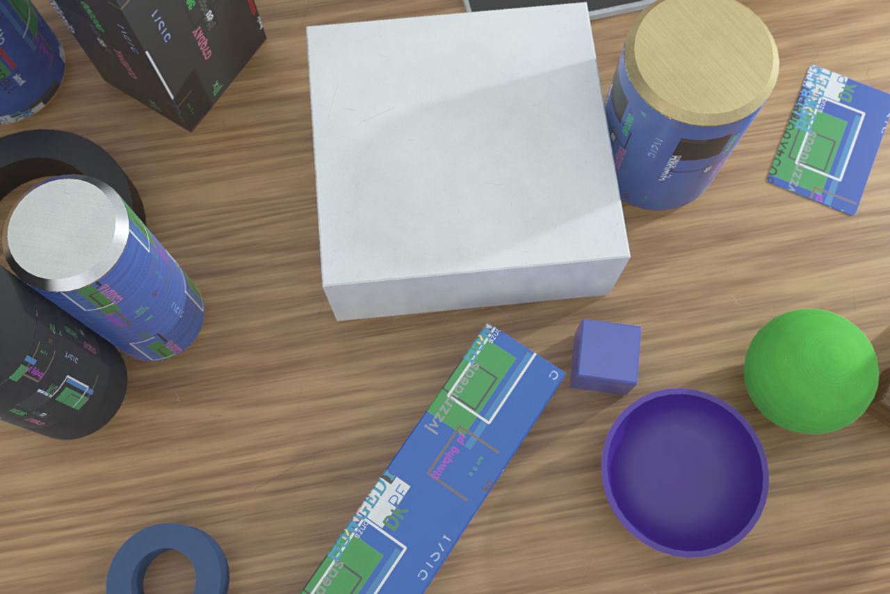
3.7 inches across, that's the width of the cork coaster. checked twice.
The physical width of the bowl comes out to 3.3 inches.
